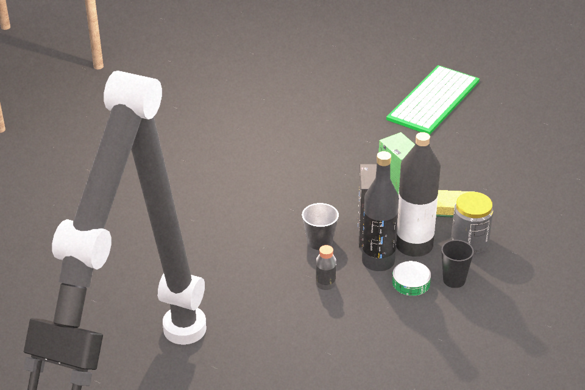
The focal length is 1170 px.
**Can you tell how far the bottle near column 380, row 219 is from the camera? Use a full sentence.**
The distance between the lens and the bottle near column 380, row 219 is 2.57 m.

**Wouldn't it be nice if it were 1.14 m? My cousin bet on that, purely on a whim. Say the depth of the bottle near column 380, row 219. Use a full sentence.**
The camera is separated from the bottle near column 380, row 219 by 2.57 m.

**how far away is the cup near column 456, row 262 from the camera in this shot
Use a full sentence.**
The scene depth at the cup near column 456, row 262 is 2.56 m.

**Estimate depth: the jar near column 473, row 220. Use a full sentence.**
The camera is separated from the jar near column 473, row 220 by 2.64 m.

